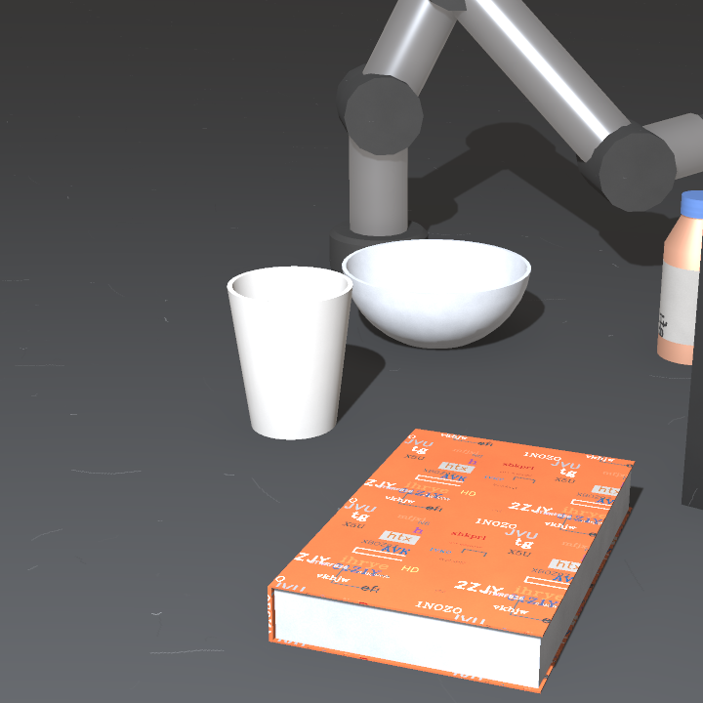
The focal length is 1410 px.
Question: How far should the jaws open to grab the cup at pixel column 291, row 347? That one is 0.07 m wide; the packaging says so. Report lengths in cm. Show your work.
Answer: Actual size = 7.0 cm, as given
There's nothing to calculate: the width is 7.0 cm.
